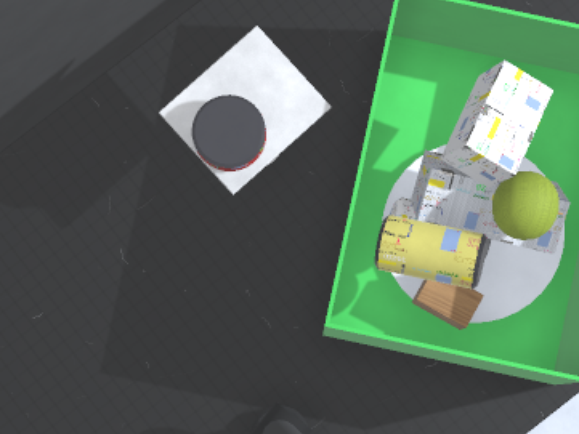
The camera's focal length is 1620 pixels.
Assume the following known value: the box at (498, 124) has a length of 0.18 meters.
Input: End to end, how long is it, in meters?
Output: 0.18 meters
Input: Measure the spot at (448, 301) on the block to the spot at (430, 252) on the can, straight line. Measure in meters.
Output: Approx. 0.17 meters
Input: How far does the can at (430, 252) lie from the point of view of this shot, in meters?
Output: Approx. 2.52 meters
